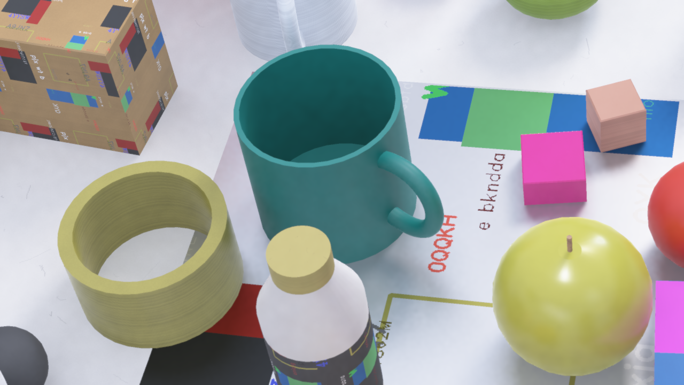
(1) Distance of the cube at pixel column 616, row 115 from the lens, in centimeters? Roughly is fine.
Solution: 89 cm.
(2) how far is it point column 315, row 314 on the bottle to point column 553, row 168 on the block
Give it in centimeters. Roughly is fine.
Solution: 21 cm.
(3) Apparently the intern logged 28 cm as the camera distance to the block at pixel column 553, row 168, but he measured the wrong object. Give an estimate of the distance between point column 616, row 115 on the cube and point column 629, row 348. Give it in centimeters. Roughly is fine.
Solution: 16 cm.
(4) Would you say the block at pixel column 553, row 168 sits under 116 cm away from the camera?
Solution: Yes.
